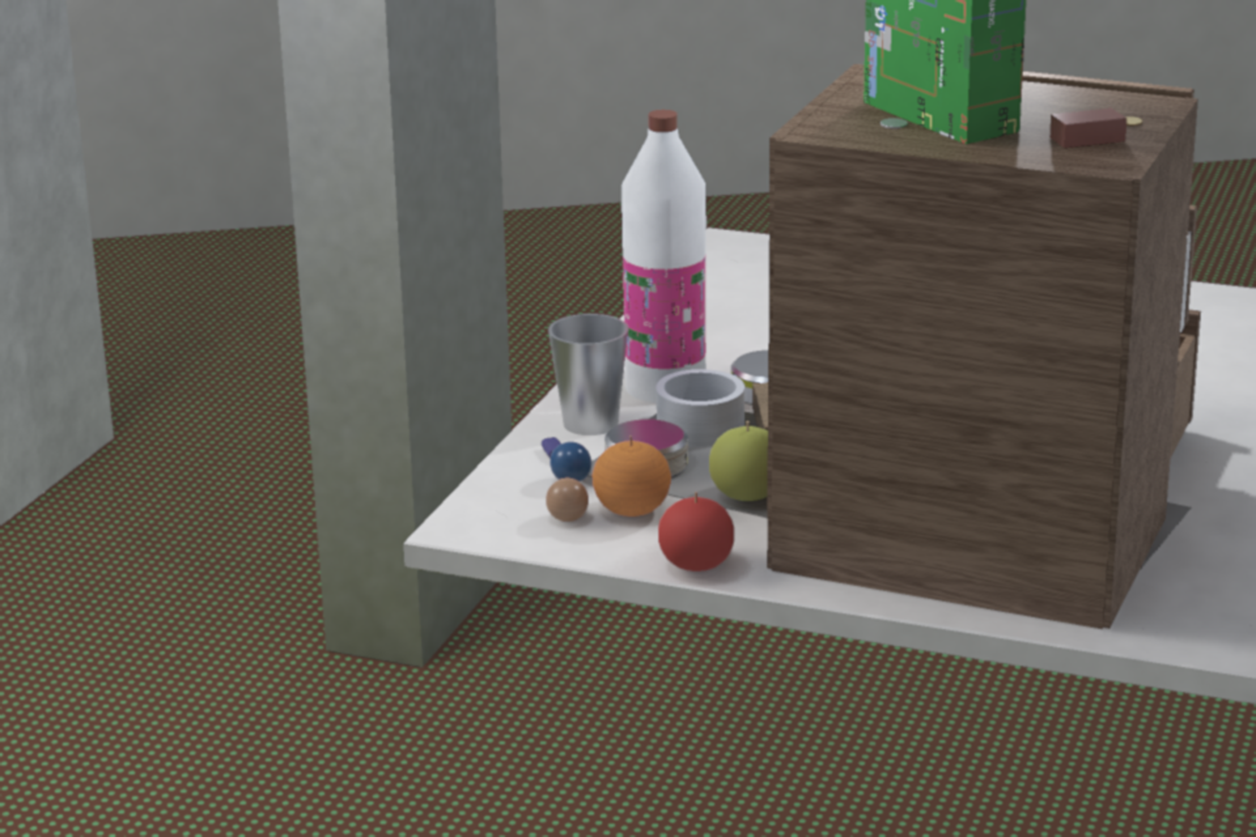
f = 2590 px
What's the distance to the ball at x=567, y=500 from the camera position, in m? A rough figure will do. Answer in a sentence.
The range from the camera to the ball at x=567, y=500 is 2.5 meters.

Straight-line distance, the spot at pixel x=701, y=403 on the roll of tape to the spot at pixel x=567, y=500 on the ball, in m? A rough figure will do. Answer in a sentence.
As the crow flies, the spot at pixel x=701, y=403 on the roll of tape to the spot at pixel x=567, y=500 on the ball is 0.2 meters.

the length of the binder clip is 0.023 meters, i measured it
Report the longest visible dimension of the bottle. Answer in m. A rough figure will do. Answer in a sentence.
Along its longest axis, the bottle measures 0.3 meters.

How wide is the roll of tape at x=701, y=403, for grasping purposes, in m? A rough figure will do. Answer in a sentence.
The roll of tape at x=701, y=403 measures 0.1 meters across.

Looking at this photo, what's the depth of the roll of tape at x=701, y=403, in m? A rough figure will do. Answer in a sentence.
The z-distance from the camera to the roll of tape at x=701, y=403 is 2.7 meters.

